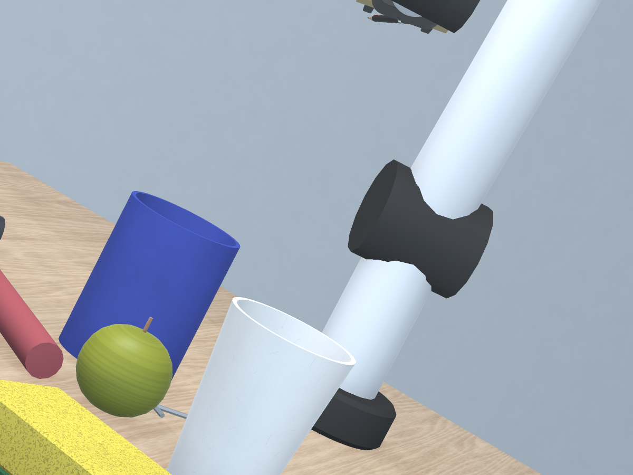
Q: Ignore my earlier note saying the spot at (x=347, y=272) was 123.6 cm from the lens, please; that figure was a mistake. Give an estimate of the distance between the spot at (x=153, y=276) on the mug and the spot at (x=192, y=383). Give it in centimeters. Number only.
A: 13.7
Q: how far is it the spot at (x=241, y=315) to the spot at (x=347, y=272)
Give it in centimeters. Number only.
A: 445.7
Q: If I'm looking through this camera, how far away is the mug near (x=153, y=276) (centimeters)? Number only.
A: 122.7
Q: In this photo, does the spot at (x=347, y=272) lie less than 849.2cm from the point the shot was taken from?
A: yes
